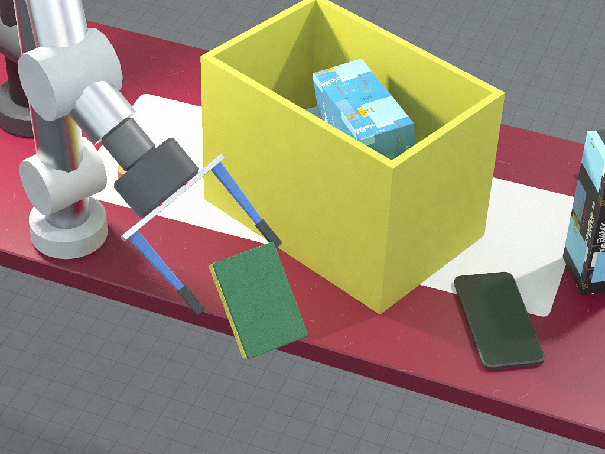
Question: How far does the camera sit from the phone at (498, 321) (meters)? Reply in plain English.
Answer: The depth of the phone at (498, 321) is 1.68 metres.

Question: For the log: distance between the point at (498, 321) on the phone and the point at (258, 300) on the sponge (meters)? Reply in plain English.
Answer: The vector from the point at (498, 321) on the phone to the point at (258, 300) on the sponge has a length of 0.36 metres.

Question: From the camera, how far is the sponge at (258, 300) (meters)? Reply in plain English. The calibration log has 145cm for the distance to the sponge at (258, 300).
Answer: The range from the camera to the sponge at (258, 300) is 1.45 metres.

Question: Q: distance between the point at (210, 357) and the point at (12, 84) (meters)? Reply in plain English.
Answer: The Euclidean distance from the point at (210, 357) to the point at (12, 84) measures 0.94 metres.

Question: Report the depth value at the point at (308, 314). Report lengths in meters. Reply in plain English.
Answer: The z-distance from the camera to the point at (308, 314) is 1.69 metres.

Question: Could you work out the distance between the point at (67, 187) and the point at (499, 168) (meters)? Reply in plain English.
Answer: Measured point to point, the point at (67, 187) and the point at (499, 168) are 0.58 metres apart.

